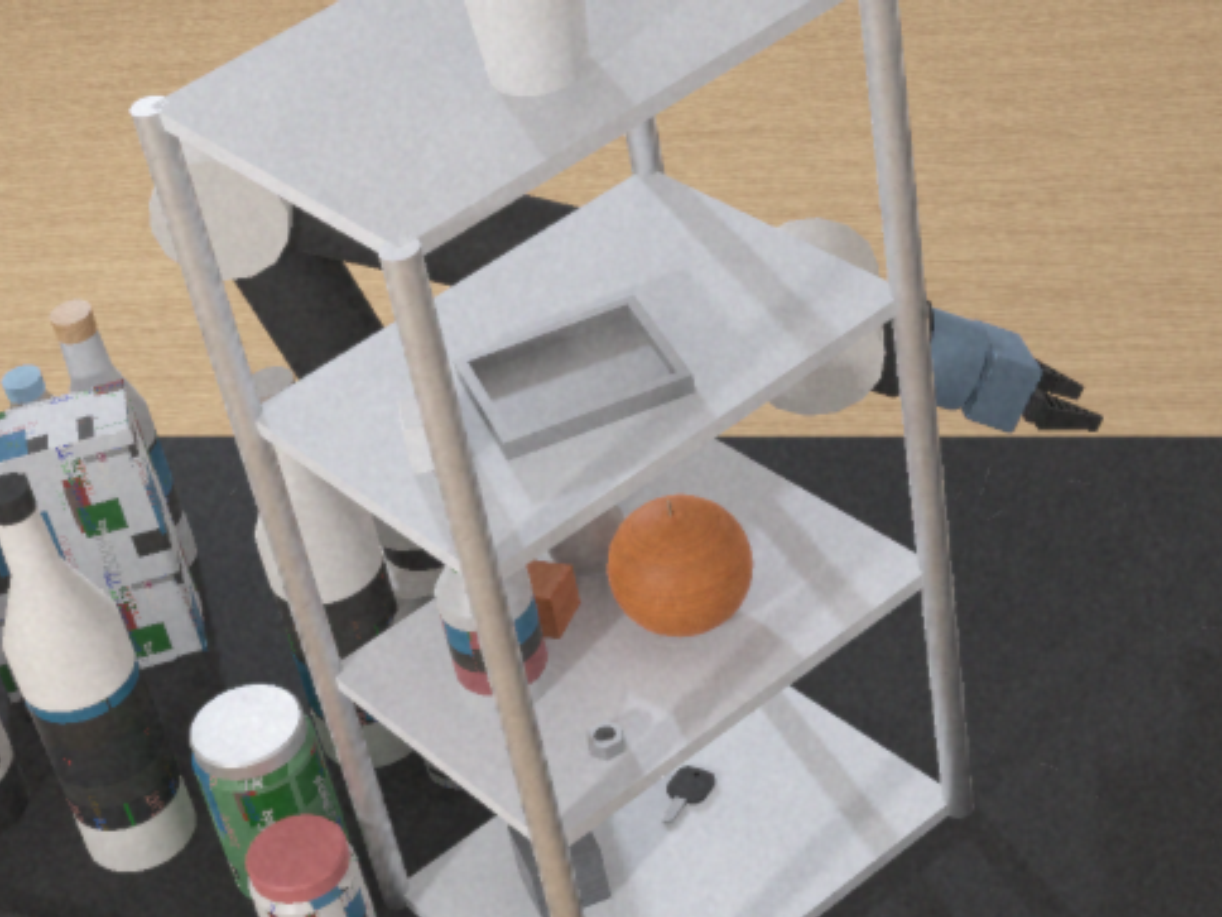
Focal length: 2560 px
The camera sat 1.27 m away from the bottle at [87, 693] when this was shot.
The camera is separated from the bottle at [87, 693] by 1.27 m.
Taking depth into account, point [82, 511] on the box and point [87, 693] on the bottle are 0.16 m apart.
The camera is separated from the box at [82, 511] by 1.4 m.
